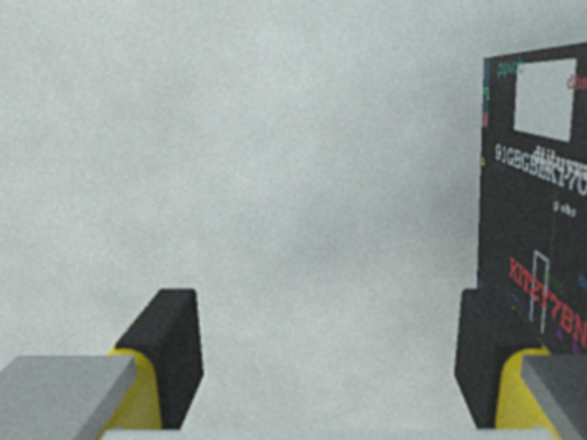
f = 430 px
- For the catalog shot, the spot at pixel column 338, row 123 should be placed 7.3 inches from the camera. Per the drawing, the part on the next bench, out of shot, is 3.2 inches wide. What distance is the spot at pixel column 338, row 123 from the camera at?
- Looks like 6 inches.
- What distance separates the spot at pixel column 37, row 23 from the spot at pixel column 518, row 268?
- I'd say 6.9 inches.
